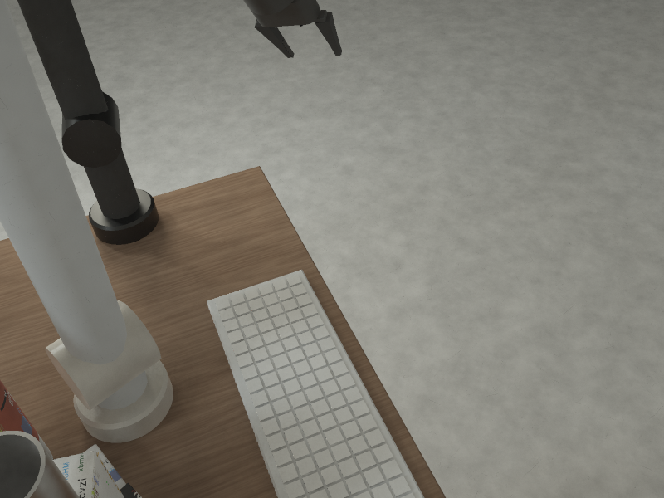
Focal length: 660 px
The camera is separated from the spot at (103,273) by 581 mm.
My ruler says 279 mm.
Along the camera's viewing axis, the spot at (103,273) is 279 mm out.
